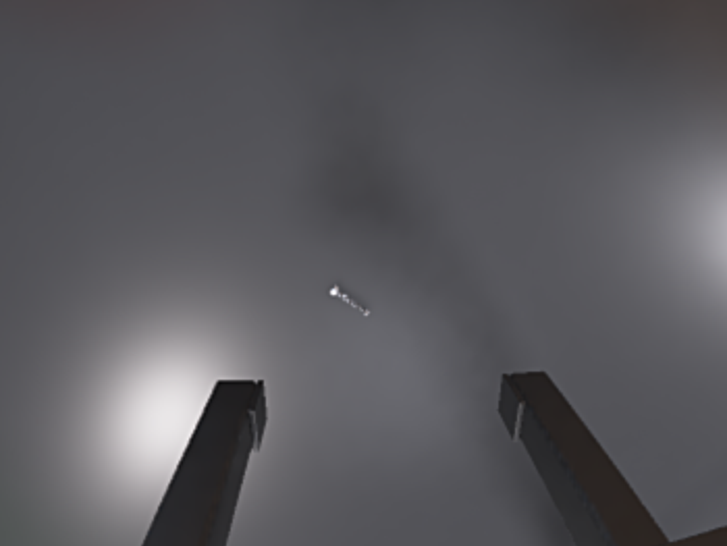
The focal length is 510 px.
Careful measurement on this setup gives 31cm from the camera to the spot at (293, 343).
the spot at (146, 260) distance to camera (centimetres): 29.3
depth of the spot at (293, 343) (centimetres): 31
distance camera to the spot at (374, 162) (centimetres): 28.1
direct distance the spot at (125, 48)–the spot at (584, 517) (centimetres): 30.8
